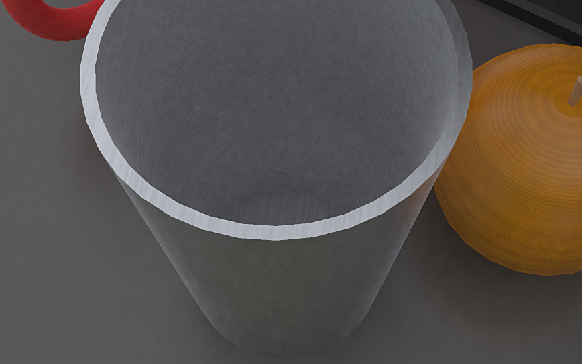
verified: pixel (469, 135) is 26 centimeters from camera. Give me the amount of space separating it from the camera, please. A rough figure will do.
26 centimeters.

